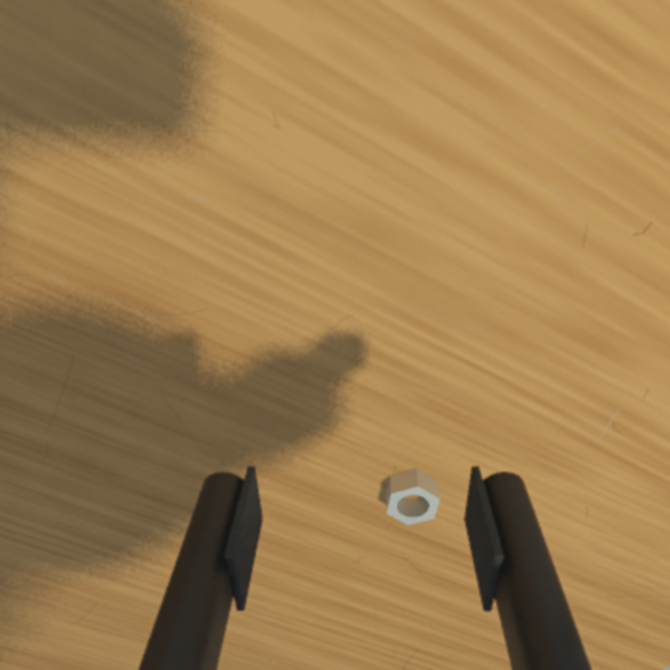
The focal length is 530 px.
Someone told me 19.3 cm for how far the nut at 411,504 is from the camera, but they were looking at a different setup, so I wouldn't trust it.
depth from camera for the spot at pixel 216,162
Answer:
15.5 cm
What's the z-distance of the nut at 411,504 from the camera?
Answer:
21.3 cm
